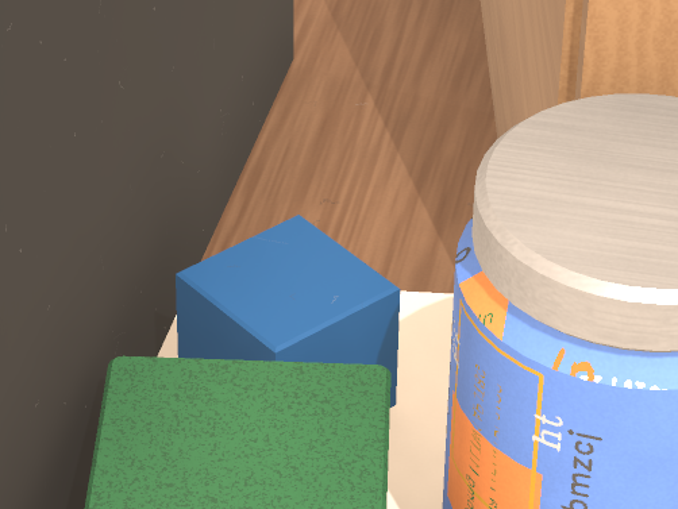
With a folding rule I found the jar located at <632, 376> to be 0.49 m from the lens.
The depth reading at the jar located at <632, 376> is 0.49 m.
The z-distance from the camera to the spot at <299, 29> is 0.737 m.
